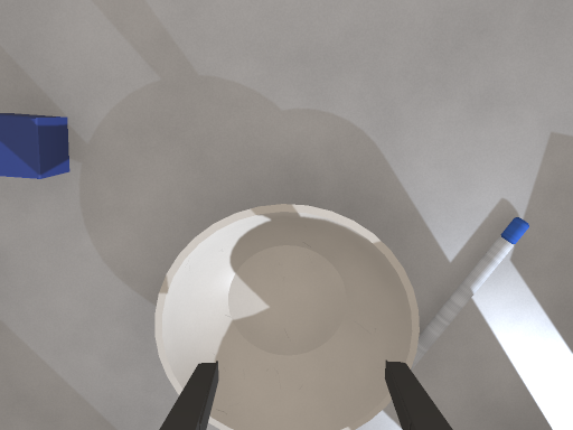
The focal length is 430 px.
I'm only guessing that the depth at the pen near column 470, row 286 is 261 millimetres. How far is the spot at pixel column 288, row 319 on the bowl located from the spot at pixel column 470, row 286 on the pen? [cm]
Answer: 8.7 centimetres
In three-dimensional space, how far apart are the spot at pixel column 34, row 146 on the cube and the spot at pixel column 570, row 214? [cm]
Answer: 23.4 centimetres
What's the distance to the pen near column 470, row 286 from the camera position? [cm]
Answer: 20 centimetres
